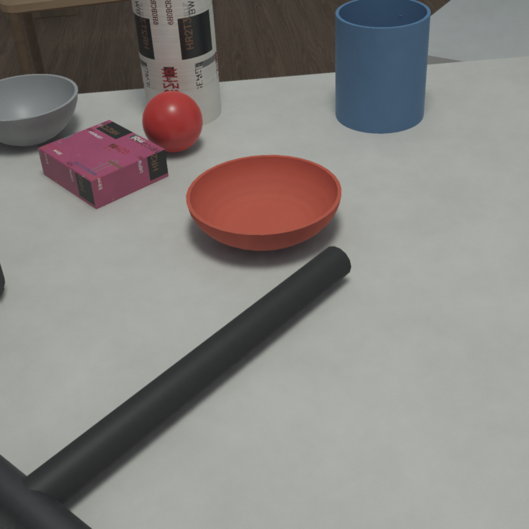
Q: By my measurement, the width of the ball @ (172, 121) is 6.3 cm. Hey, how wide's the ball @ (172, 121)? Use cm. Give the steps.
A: Physical size = 6.3 cm (from the question)
Answer: 6.3 cm
